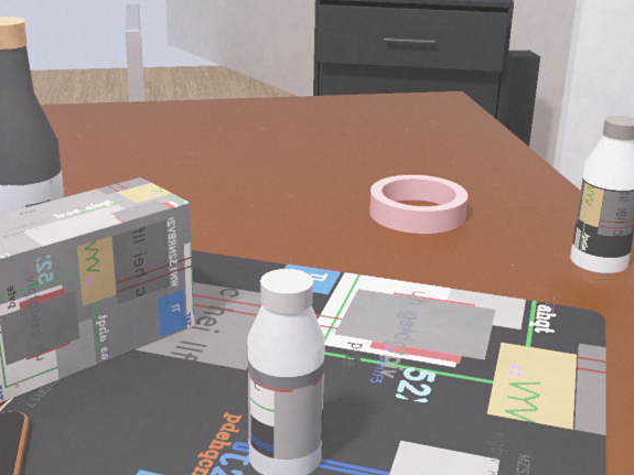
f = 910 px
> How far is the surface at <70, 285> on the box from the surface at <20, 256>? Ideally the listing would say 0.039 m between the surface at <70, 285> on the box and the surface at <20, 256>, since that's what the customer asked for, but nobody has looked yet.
That's roughly 0.046 m.
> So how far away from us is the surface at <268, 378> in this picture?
0.527 m or so.
